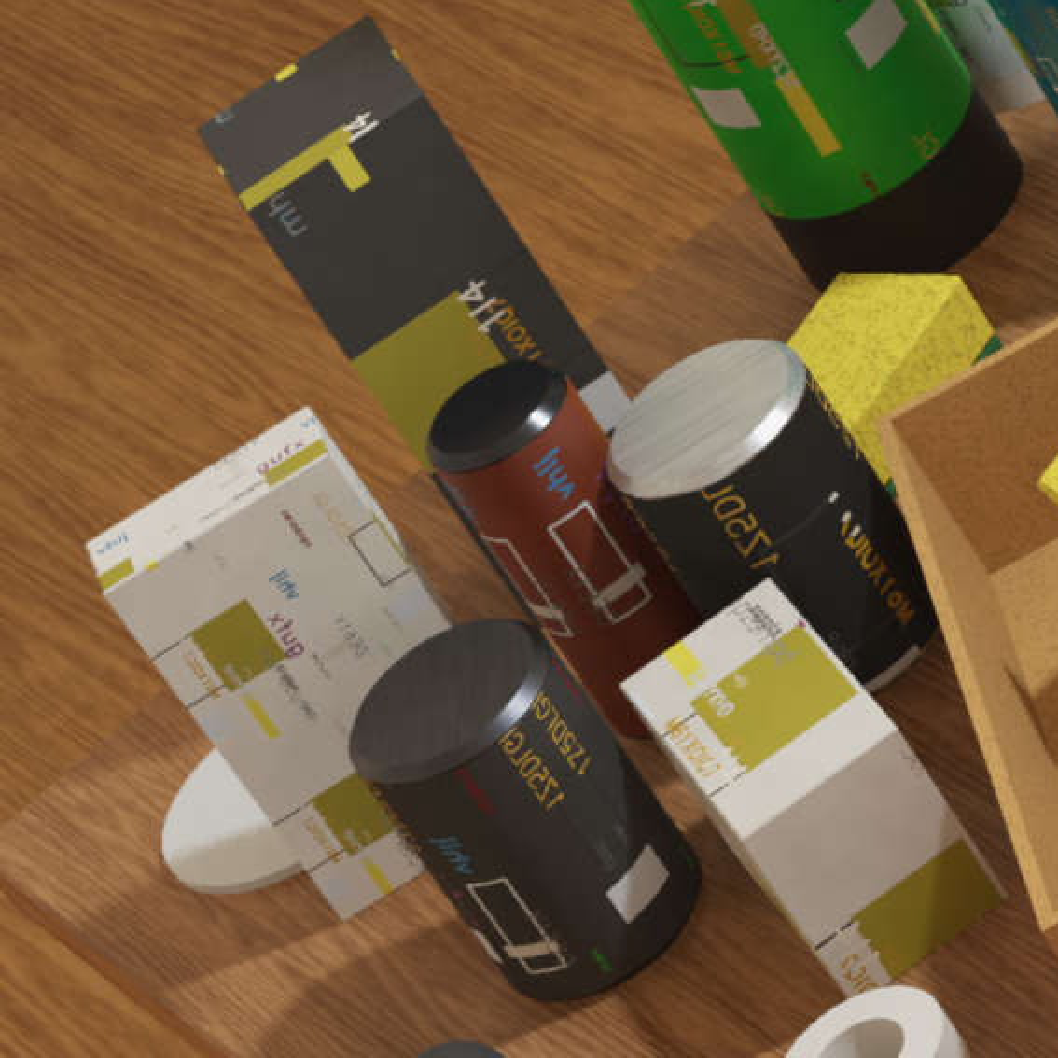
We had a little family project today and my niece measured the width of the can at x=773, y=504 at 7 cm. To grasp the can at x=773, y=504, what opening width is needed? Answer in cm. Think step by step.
Actual span ~ 7.0 cm (from the question)
There's nothing to calculate: the width is 7.0 cm.
